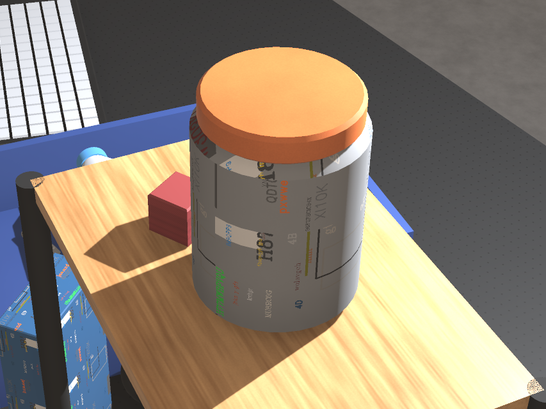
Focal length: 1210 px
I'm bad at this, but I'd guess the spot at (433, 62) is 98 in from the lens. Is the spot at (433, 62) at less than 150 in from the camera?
yes
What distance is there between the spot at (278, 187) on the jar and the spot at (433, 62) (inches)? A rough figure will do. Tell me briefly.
Around 97 in.
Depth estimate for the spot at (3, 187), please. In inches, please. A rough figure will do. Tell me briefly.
Close to 46 in.
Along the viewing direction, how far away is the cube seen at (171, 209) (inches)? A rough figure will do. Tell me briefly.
26 in from the camera.
